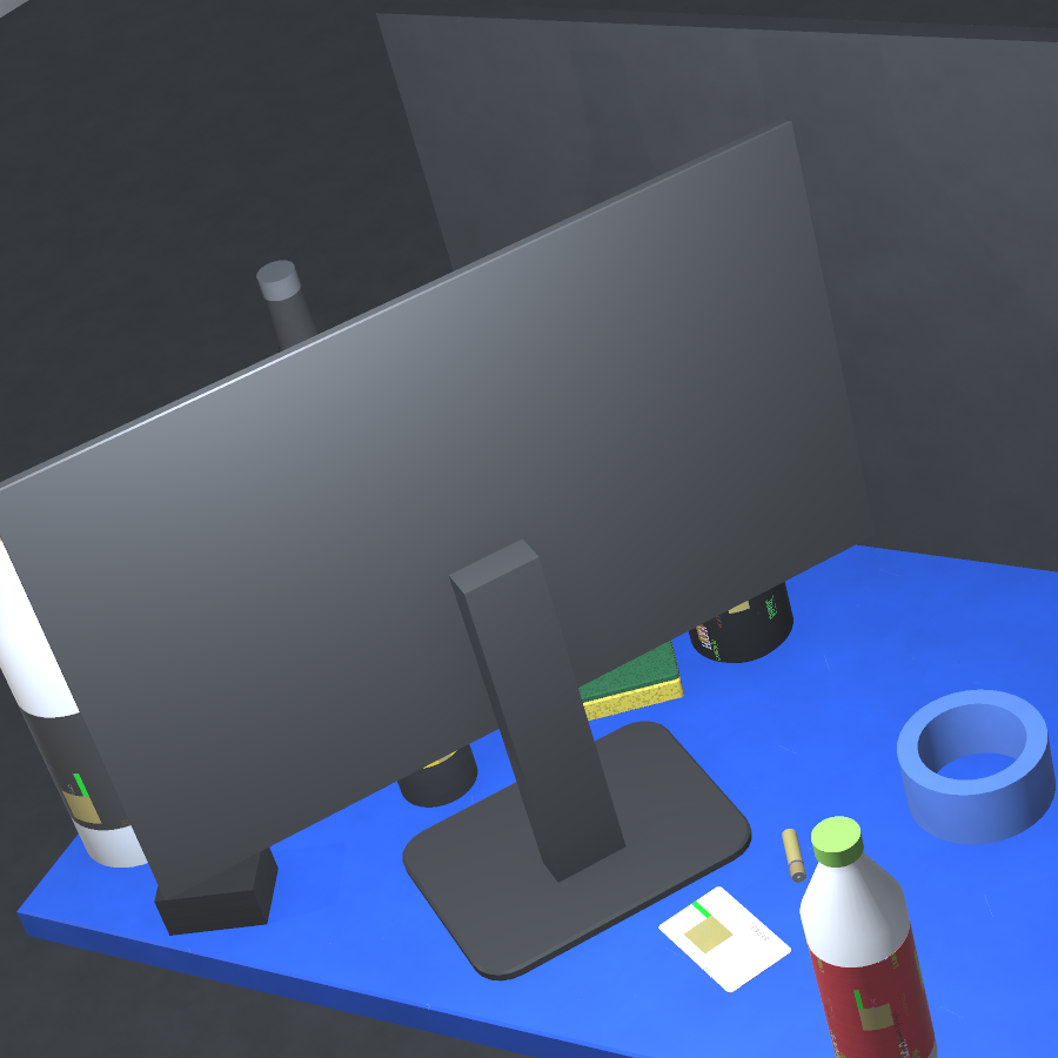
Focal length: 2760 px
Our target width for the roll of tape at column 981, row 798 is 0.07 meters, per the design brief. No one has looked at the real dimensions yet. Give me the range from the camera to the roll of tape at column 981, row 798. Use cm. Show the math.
Real size ≈ 10.3 cm
Edges: (902, 781), (1050, 752)
Size in pixels = √((1050 - 902)² + (781 - 752)²) = 151 px
Distance = focal length · real size / size in pixels = 2760 · 10.3 / 151 = 188.3 cm
